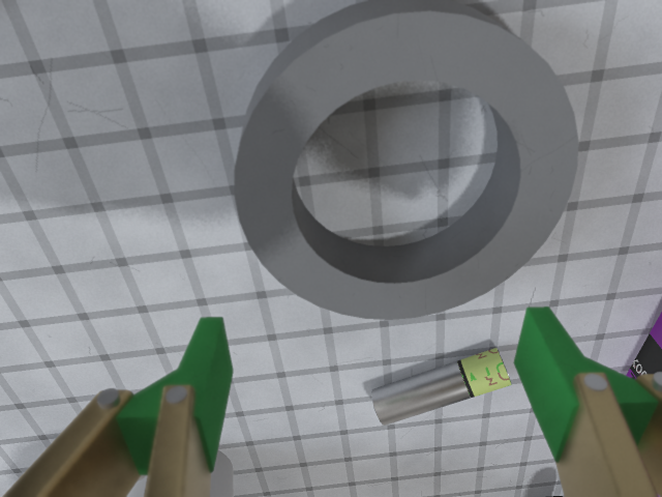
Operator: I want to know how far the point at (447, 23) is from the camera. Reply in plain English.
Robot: About 14.2 cm.
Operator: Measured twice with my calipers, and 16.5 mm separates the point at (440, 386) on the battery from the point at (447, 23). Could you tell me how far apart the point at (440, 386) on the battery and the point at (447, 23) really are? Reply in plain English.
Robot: That 16.5 mm doesn't fit this picture. I'd estimate 16.5 cm.
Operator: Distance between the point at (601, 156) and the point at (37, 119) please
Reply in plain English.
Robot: Approximately 20.2 cm.
